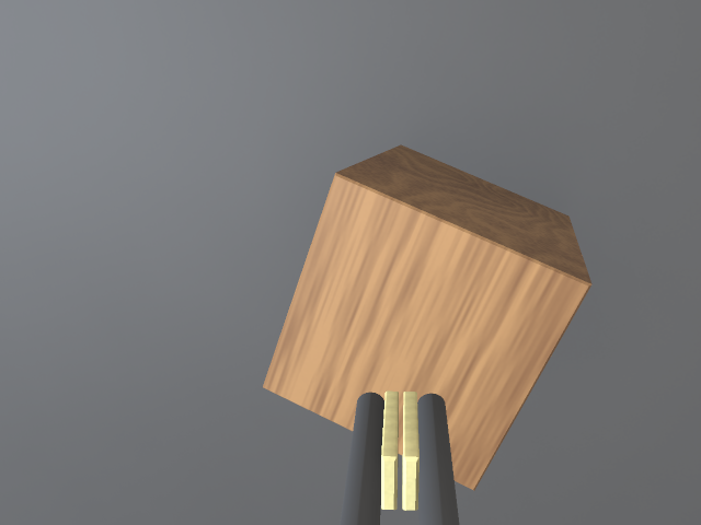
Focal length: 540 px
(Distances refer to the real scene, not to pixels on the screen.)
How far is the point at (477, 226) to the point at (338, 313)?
32 millimetres
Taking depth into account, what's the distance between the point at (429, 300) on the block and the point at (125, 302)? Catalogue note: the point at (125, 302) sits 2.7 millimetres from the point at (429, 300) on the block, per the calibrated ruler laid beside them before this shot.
I think there's been a mix-up: it looks like 136 millimetres, not 2.7 millimetres.
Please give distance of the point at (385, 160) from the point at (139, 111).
92 millimetres
